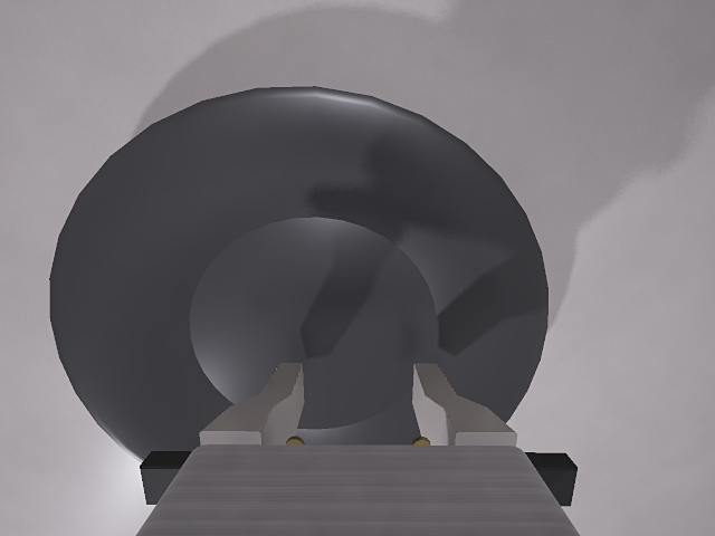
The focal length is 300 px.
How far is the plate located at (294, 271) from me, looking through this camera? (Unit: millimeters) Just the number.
124
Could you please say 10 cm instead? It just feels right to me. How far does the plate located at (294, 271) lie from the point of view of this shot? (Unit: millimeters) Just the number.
124
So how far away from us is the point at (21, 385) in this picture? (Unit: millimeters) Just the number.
140
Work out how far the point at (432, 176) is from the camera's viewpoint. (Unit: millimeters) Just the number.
104
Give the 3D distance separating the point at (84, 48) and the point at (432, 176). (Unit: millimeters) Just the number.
121
